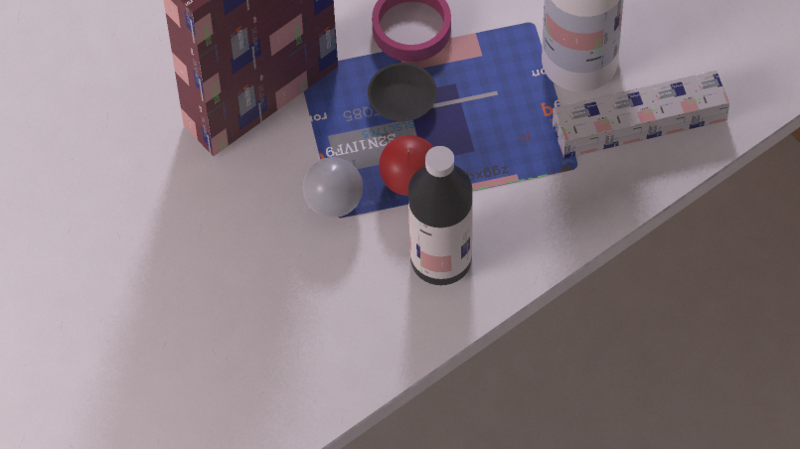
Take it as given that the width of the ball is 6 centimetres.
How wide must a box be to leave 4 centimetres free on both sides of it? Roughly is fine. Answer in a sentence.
It works out to 14 centimetres.
